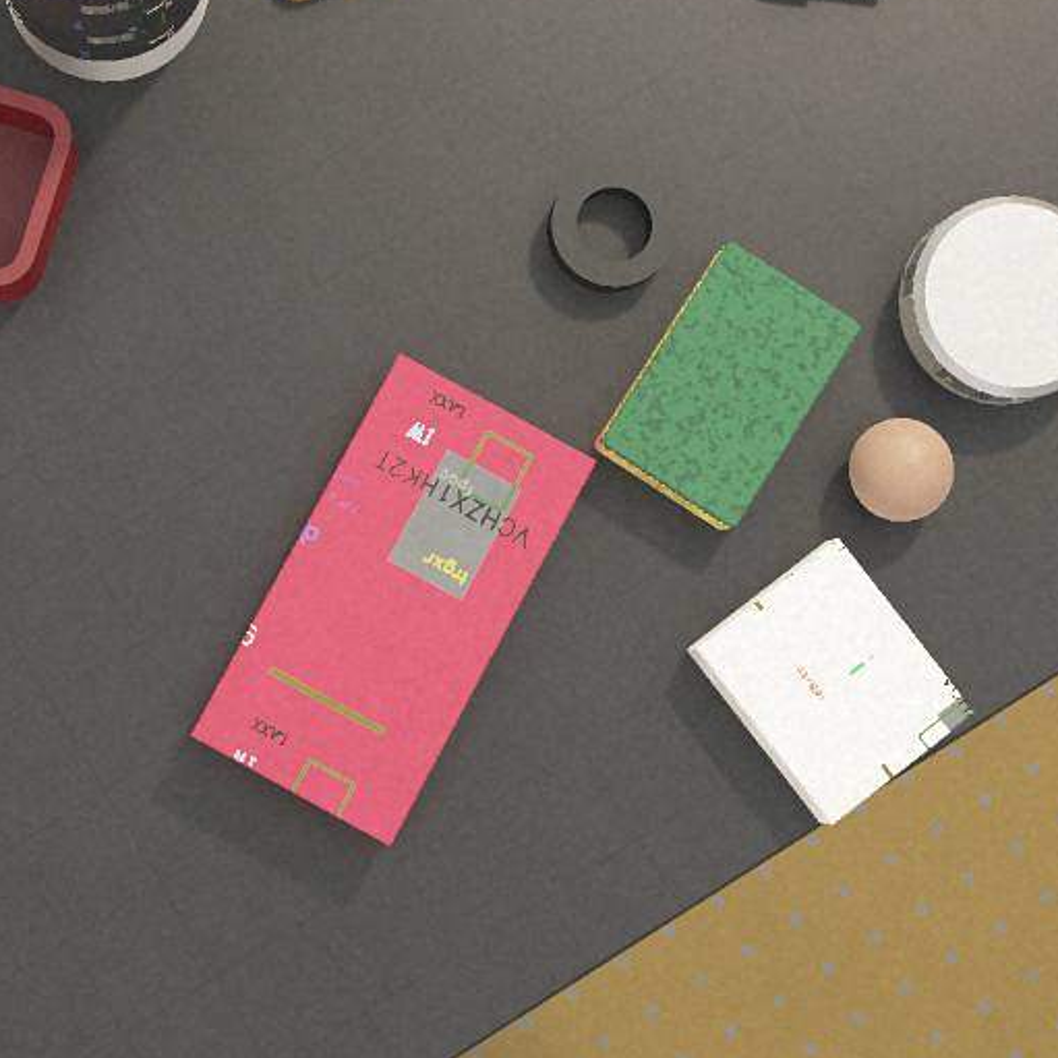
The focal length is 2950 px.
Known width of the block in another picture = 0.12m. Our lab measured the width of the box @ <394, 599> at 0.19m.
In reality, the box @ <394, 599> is 0.19m wide.
